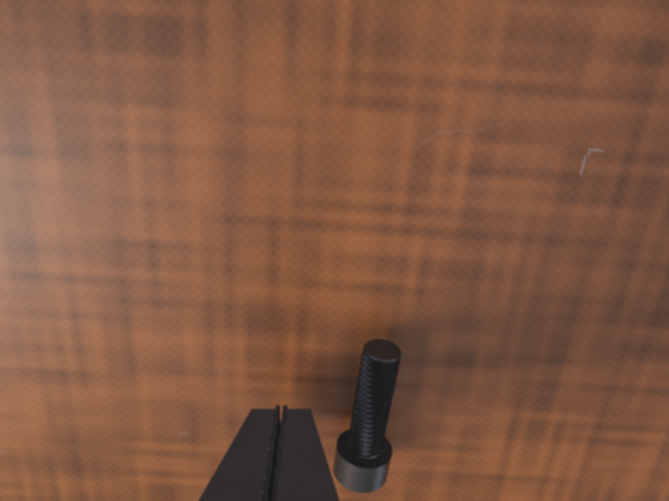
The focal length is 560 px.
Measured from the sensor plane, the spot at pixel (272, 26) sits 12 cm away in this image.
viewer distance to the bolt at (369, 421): 14.8 cm
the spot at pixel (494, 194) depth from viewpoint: 13.5 cm
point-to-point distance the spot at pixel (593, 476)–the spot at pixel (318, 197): 12.3 cm
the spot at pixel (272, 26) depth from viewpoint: 12 cm
